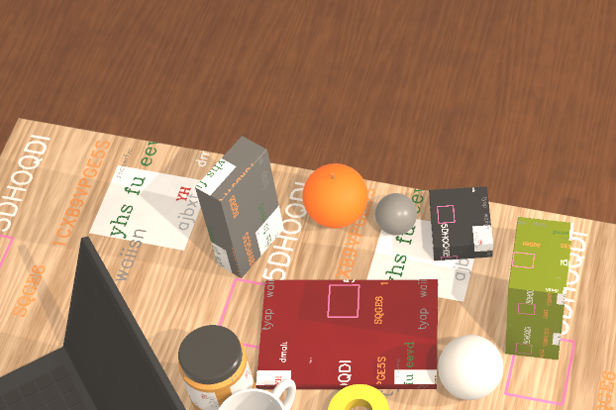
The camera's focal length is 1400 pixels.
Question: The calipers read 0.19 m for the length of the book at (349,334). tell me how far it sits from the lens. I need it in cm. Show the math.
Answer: Actual size = 19.0 cm, as given
Opposite edges: (260, 334), (437, 334)
Size in the image = 437 - 260 = 177 px
Distance from the camera = focal length * actual size / size in the image = 1400 * 19.0 / 177 = 150.3 cm
